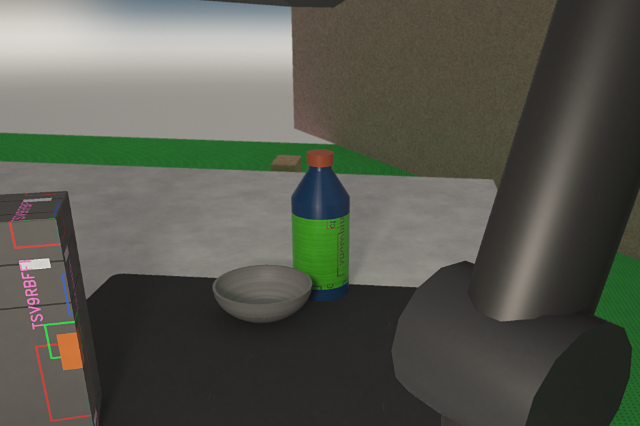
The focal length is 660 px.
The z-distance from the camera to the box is 48.7 cm.
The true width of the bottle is 6.6 cm.
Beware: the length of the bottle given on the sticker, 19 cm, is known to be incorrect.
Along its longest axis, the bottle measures 17.7 cm.
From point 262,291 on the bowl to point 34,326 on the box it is 32.6 cm.
